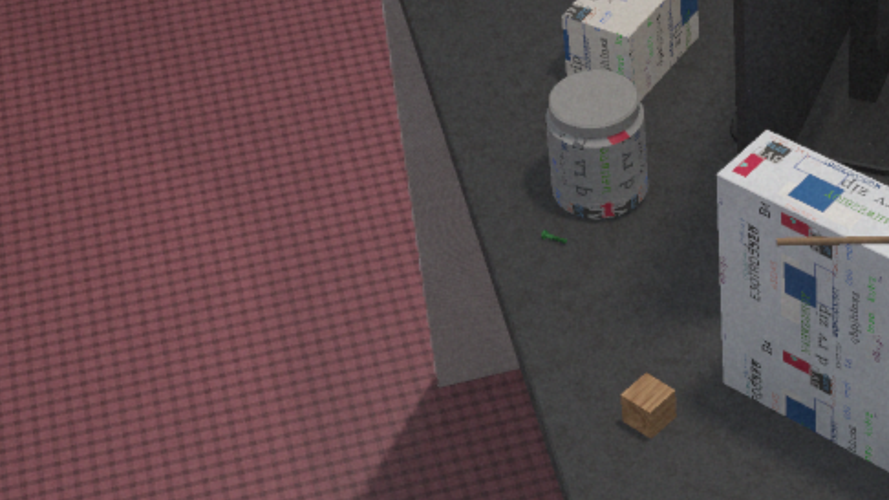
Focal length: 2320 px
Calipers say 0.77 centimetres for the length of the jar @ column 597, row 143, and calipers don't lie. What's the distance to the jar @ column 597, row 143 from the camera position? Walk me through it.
0.77 centimetres can't be right, so I'll go by the picture.
Actual size ≈ 12.2 cm
Endpoints: (590, 70), (603, 216)
Size in pixels = sqrt((603 - 590)^2 + (216 - 70)^2) = 147 px
Distance = focal length * actual size / size in pixels = 2320 * 12.2 / 147 = 192.5 cm
